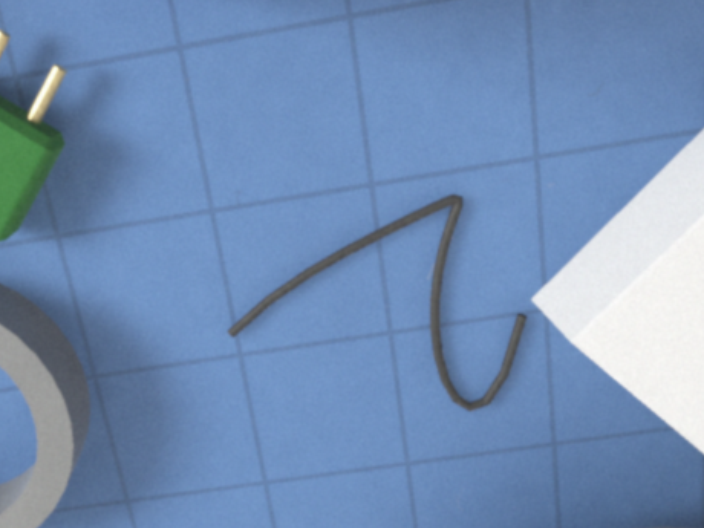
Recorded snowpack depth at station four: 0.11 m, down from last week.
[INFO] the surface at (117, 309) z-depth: 0.243 m
